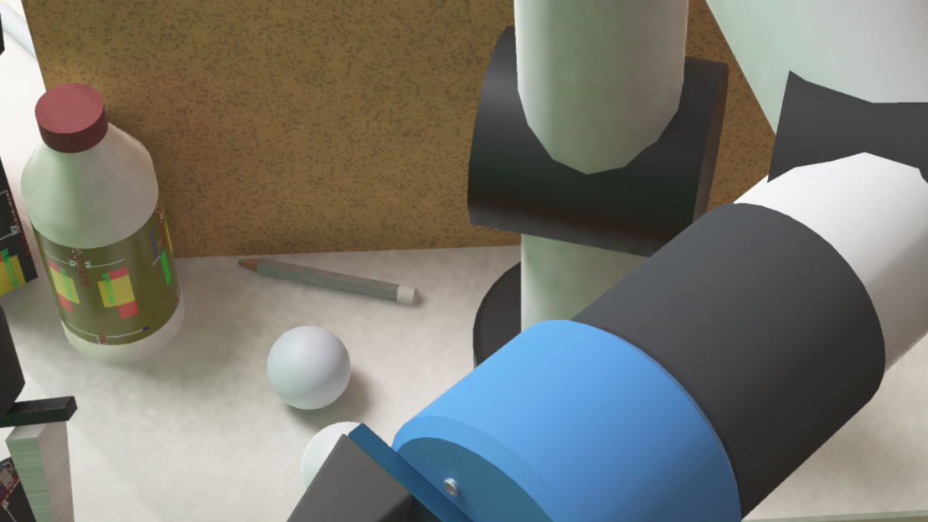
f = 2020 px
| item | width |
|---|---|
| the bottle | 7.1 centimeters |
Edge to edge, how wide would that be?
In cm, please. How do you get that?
Physical size ~ 7.1 cm (your figure)
There's nothing to calculate: the width is 7.1 cm.
